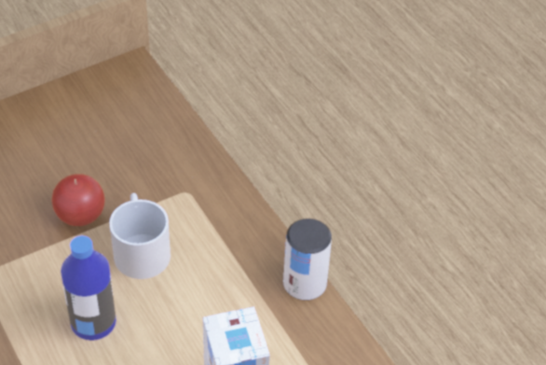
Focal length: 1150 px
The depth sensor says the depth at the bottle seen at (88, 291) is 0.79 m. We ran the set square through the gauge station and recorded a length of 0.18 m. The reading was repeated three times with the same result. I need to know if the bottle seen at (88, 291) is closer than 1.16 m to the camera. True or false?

True.

